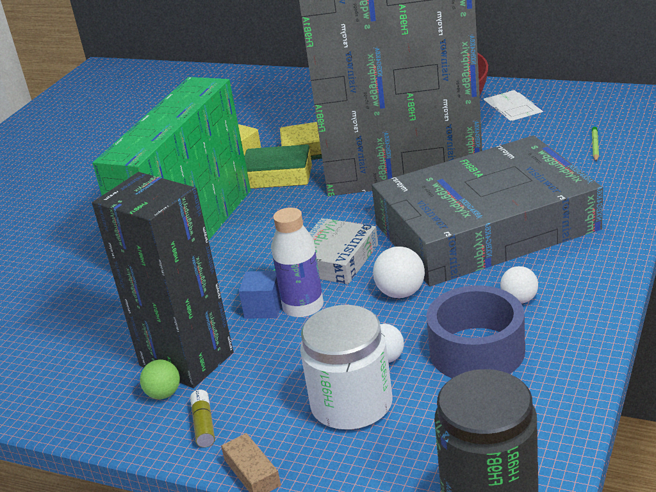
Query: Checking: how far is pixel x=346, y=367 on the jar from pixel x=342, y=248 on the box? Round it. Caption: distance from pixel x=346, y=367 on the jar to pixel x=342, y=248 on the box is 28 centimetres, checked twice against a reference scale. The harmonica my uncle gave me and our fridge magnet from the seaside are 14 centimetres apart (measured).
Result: 28 centimetres
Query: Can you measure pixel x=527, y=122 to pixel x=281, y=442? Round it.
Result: roughly 68 centimetres
